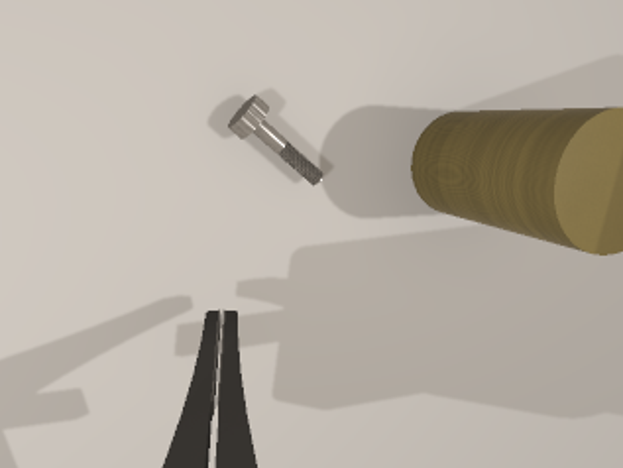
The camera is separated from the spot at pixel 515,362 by 252 mm.
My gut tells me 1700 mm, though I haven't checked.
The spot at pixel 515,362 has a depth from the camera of 252 mm.
